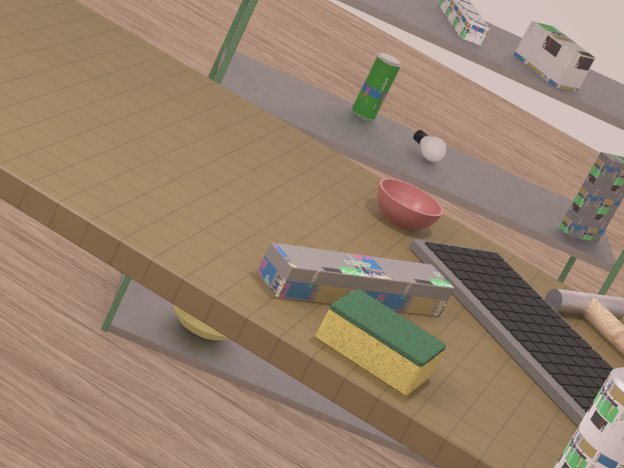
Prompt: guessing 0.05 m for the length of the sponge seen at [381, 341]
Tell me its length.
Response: 0.11 m.

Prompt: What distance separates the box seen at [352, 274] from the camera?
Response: 1.67 m.

